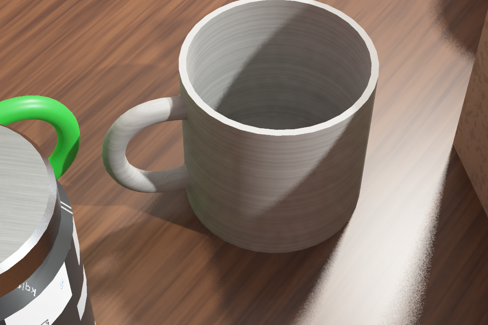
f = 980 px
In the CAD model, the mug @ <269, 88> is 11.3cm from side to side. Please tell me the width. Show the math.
True span = 11.3 cm (from the question)
No estimate is needed, so the answer is 11.3 cm.
